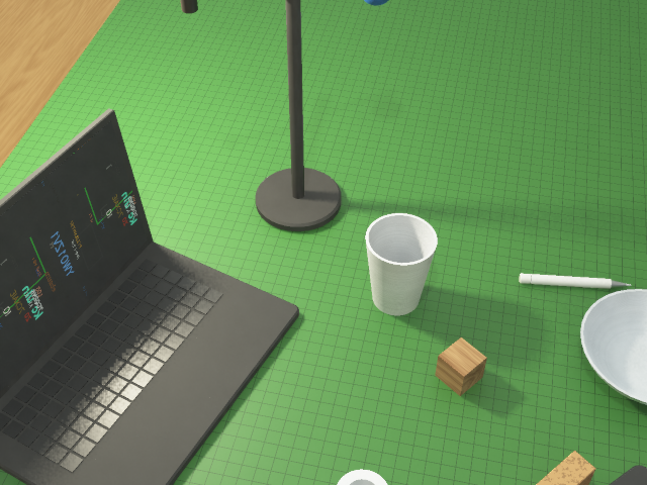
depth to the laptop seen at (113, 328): 988 mm
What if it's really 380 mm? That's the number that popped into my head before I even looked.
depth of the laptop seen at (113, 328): 988 mm
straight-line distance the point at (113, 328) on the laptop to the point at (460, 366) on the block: 384 mm
